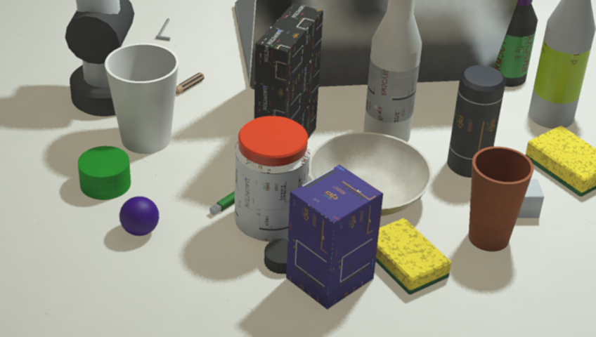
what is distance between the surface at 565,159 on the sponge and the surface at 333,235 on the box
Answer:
approx. 0.385 meters
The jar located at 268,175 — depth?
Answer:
approx. 1.175 meters
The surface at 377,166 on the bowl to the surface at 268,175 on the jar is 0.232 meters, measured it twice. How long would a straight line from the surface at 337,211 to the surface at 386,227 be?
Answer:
approx. 0.16 meters
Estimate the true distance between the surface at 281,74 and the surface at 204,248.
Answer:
approx. 0.235 meters
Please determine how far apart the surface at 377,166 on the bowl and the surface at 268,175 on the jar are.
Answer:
0.232 meters
